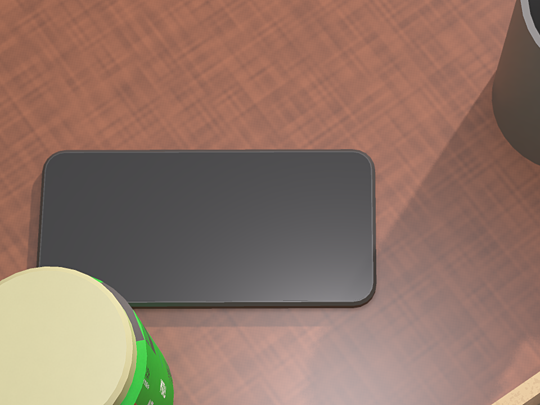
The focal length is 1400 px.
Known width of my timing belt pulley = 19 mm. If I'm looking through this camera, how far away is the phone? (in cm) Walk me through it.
Real span ≈ 7.4 cm
Edge pixels: (206, 150), (206, 308)
Span in the image = 308 - 150 = 158 px
Depth = focal length * real span / span in the image = 1400 * 7.4 / 158 = 65.6 cm
